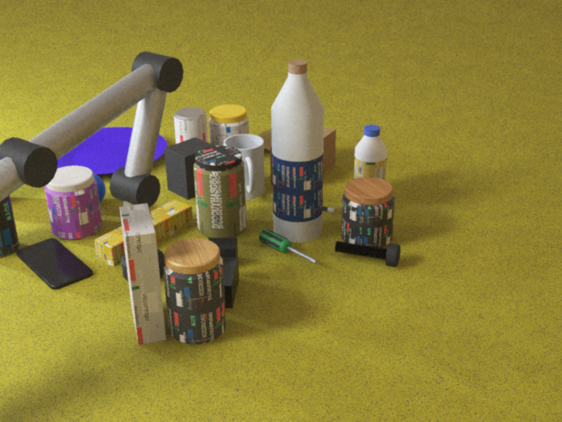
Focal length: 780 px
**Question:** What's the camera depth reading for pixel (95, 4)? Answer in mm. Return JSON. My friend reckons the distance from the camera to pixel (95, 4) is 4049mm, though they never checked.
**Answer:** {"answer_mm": 2992}

